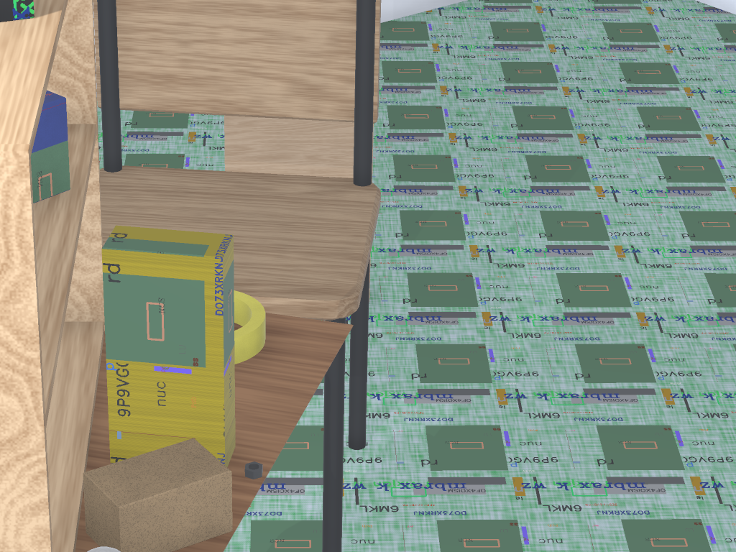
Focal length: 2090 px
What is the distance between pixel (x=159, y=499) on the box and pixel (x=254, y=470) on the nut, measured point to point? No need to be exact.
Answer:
~5 inches
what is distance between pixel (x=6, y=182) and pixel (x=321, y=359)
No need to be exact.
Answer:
23 inches or so.
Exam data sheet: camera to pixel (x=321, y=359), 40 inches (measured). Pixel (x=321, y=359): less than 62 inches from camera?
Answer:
Yep
